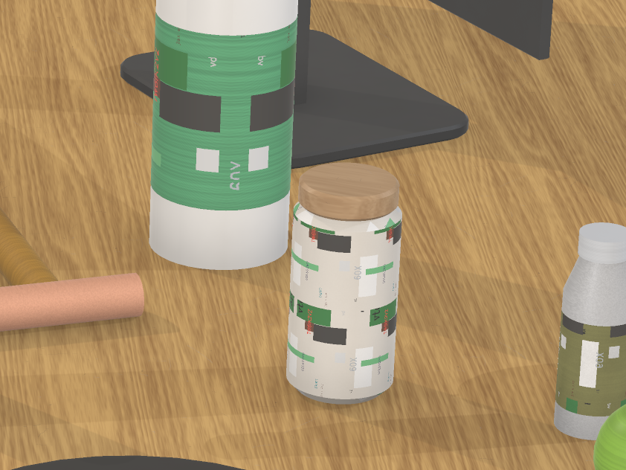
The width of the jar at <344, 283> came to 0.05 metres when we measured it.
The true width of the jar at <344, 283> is 0.05 metres.
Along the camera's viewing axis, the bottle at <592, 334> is 1.89 metres out.
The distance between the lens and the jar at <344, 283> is 1.91 metres.
